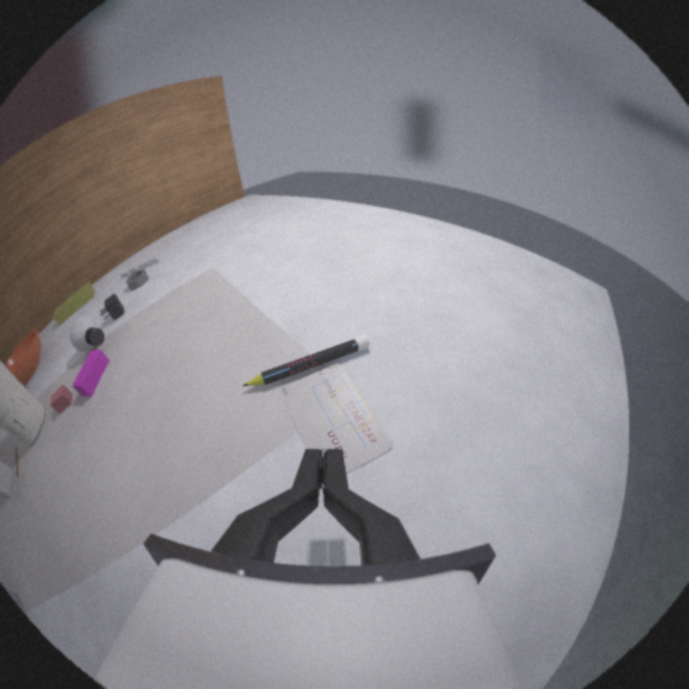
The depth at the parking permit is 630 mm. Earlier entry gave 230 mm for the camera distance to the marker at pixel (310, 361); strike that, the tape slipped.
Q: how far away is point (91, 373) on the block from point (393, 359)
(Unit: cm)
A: 34.9
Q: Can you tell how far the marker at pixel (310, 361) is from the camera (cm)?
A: 21
